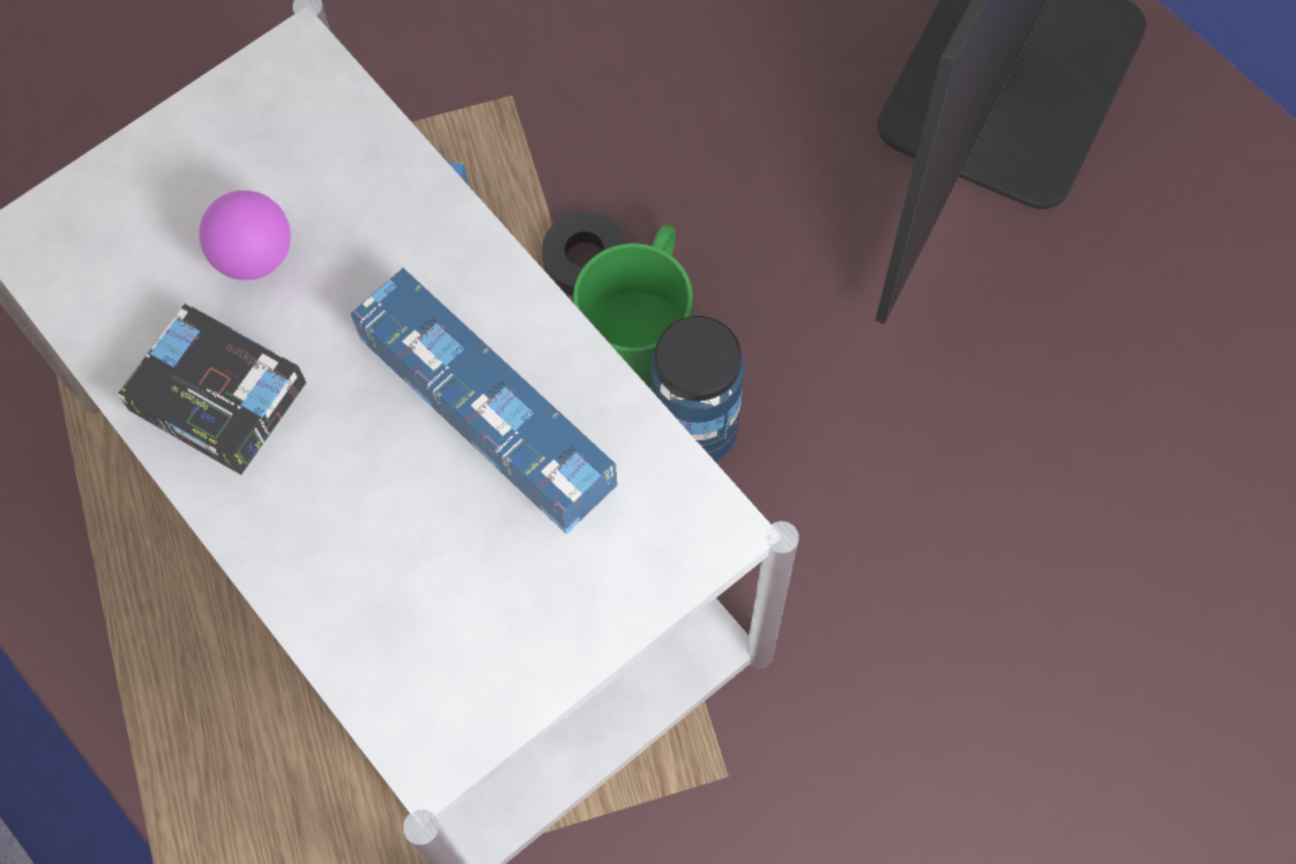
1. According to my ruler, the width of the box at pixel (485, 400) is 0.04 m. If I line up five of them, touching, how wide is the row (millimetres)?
That comes to 200mm.
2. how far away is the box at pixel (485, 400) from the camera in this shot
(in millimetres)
The depth is 898mm.
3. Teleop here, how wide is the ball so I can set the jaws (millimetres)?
45mm wide.
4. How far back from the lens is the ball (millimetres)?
Depth: 920mm.
